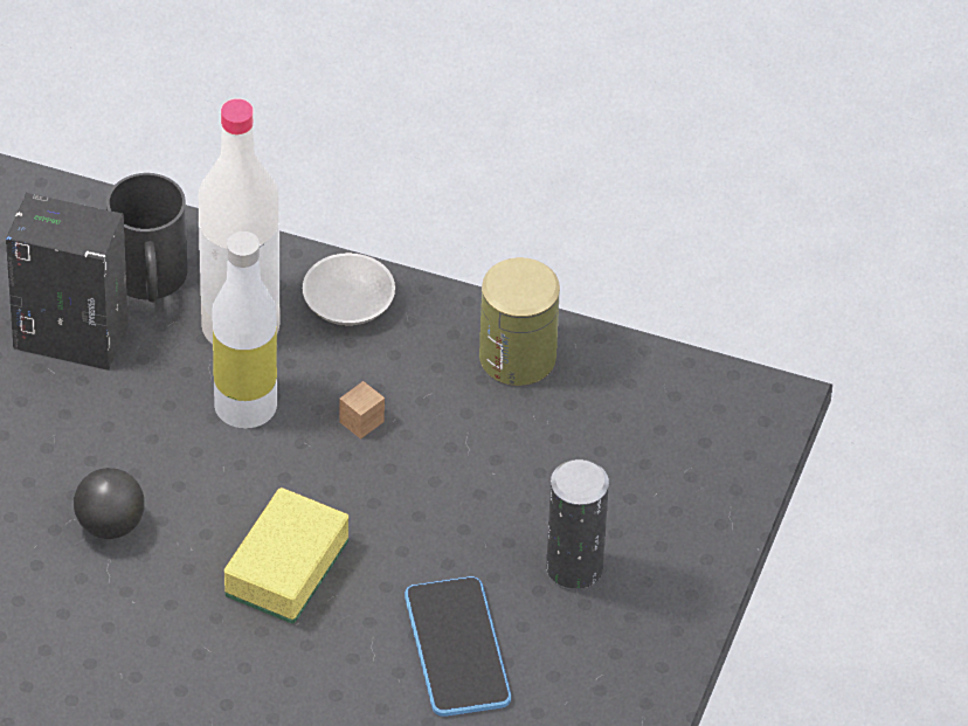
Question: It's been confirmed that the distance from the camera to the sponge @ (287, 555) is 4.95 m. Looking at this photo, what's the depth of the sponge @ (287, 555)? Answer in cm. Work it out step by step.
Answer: Distance = 495.0 cm (your figure)
There's nothing to calculate: the depth is 495.0 cm.
